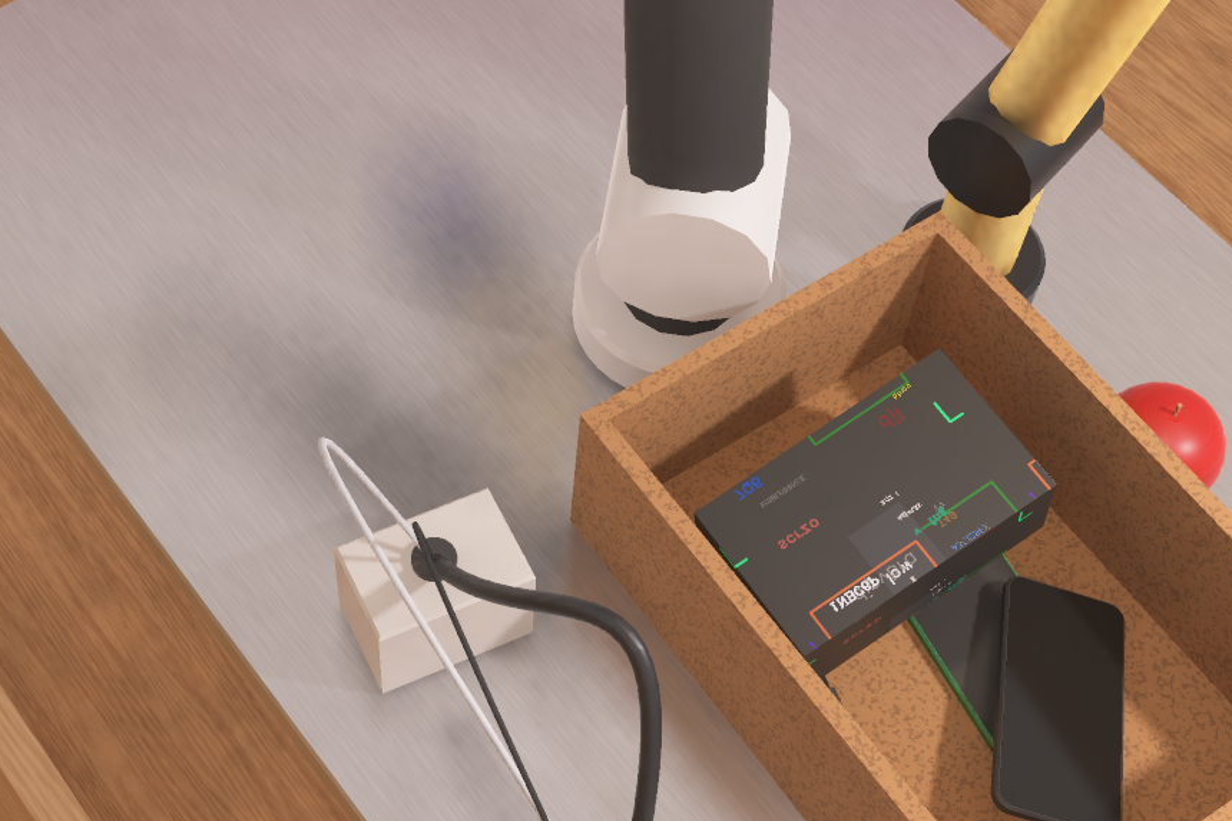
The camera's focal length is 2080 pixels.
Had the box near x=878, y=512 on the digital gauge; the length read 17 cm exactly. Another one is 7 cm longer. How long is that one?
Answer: 24 cm
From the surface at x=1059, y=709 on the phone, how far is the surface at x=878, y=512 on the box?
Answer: 16 cm
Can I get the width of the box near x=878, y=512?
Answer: 12 cm
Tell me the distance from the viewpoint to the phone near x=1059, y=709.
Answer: 118 cm
